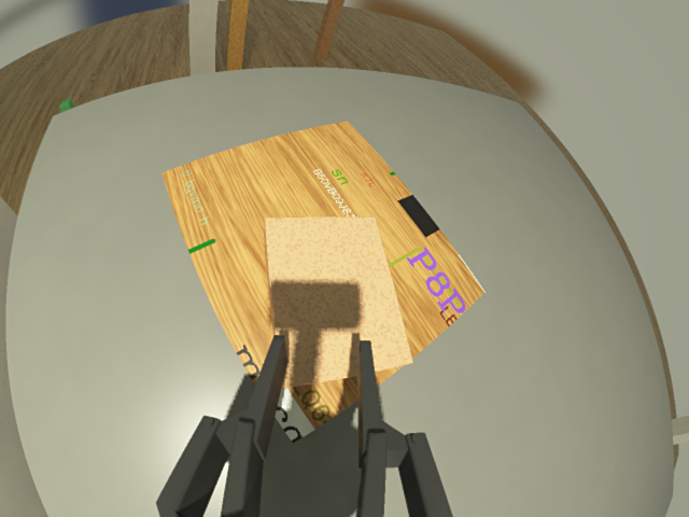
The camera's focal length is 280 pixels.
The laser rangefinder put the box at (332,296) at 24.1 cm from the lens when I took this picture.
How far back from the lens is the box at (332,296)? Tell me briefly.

Relative to the camera, the box at (332,296) sits at a depth of 24.1 cm.

